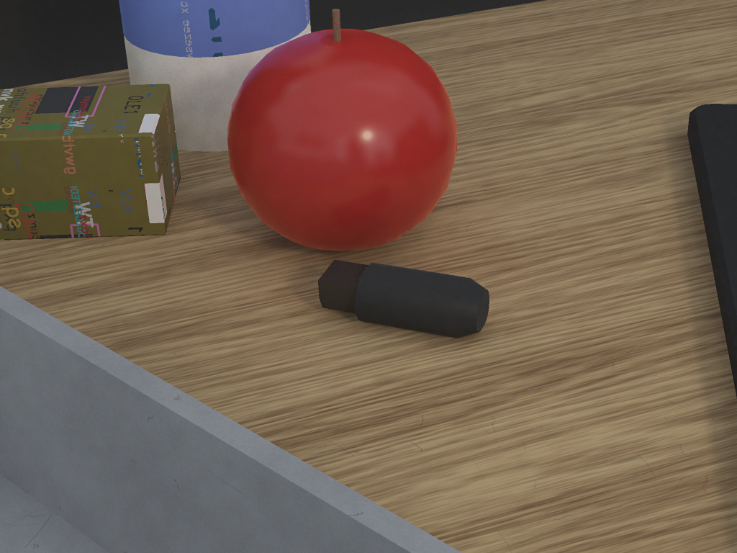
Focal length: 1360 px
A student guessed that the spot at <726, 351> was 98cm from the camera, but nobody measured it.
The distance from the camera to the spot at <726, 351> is 41cm.
